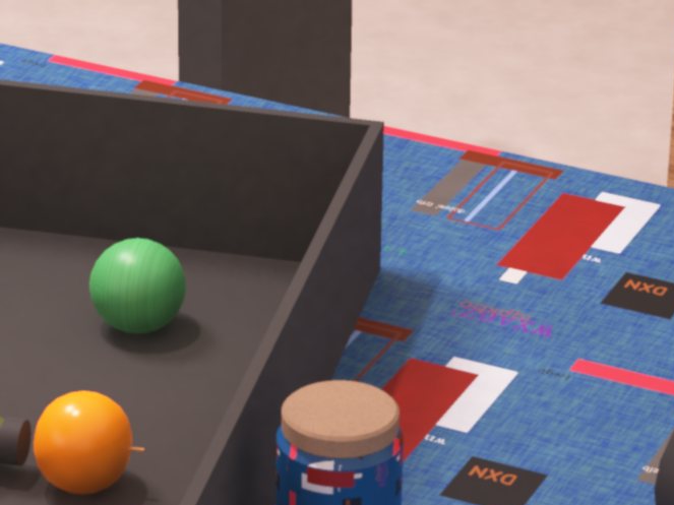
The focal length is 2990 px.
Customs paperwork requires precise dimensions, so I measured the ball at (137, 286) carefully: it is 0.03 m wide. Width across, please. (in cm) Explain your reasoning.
Physical size ≈ 3.0 cm, as given
No estimate is needed, so the answer is 3.0 cm.
